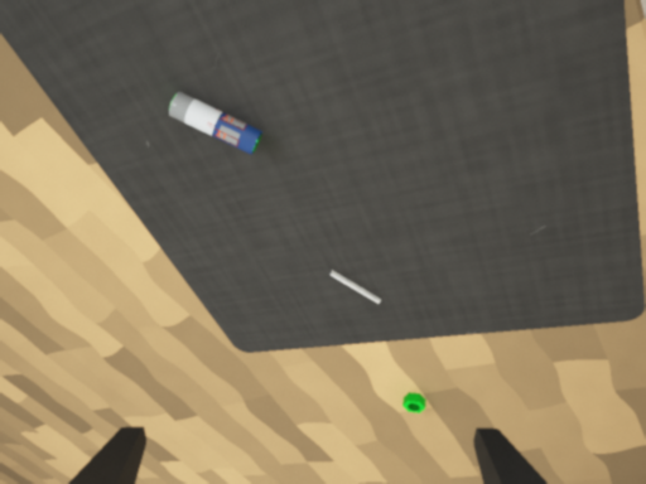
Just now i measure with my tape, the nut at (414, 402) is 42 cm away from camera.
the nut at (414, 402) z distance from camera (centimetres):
42
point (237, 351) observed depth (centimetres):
44.4
